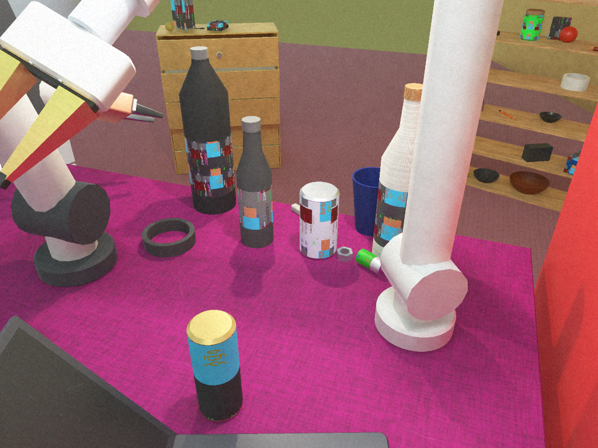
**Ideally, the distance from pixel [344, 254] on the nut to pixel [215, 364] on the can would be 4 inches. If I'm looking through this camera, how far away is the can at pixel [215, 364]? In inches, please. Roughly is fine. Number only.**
21

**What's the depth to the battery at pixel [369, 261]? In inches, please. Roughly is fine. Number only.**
32

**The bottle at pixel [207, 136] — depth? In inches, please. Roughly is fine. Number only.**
35

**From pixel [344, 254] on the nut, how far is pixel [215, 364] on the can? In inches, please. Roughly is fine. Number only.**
15

